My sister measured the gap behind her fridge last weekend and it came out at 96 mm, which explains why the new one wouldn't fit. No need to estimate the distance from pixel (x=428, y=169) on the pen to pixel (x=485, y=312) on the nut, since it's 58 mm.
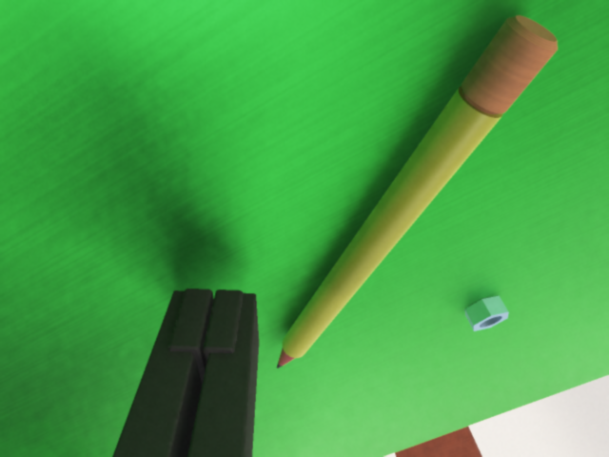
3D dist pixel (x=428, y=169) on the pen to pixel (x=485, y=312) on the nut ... 58 mm
